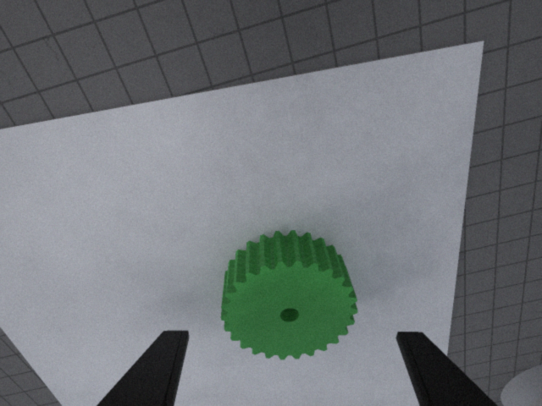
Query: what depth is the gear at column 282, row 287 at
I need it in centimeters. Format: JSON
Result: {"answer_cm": 13.5}
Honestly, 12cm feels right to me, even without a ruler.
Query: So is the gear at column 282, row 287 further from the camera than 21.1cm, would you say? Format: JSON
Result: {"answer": false}
